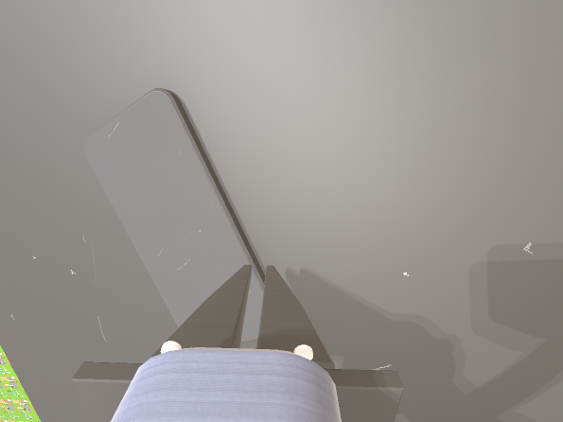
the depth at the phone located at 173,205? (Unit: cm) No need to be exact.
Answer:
17 cm
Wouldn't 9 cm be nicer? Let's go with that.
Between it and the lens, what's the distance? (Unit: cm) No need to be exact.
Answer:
17 cm
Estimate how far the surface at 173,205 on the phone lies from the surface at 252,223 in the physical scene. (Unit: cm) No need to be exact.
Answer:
5 cm
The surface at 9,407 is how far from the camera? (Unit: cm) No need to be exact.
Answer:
177 cm
